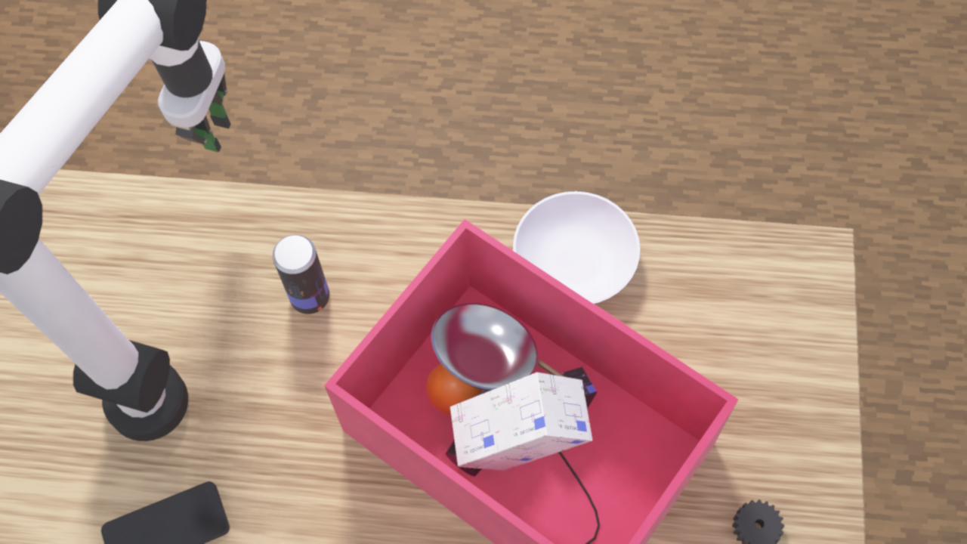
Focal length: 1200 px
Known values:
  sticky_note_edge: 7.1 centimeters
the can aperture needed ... 5 centimeters
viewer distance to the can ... 145 centimeters
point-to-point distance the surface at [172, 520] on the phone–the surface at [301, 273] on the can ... 33 centimeters
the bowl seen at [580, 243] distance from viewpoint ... 159 centimeters
